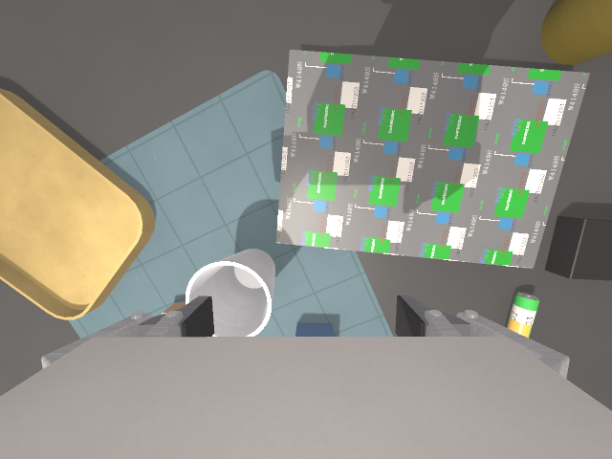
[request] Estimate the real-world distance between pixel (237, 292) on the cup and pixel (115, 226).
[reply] 154 millimeters
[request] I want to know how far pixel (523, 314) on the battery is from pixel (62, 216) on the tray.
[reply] 502 millimeters
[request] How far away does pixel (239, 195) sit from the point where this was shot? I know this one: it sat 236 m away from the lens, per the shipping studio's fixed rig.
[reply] Roughly 236 millimeters. The 236 m figure must have the wrong number or unit.
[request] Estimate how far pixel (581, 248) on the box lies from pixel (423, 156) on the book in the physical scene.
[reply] 174 millimeters
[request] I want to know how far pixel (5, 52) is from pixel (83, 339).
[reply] 337 millimeters
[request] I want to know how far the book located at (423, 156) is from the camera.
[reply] 195 millimeters
